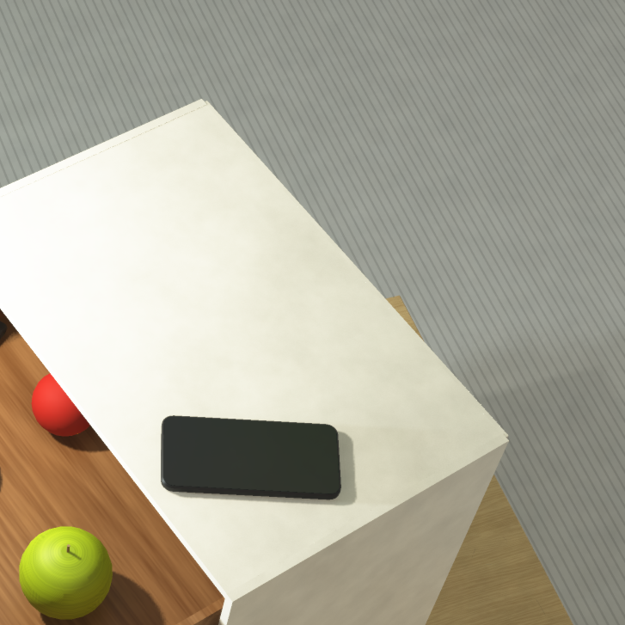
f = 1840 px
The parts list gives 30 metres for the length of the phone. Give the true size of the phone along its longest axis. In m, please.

30 metres can't be right. It looks like about 0.15 metres.

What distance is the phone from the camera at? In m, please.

1.56 metres

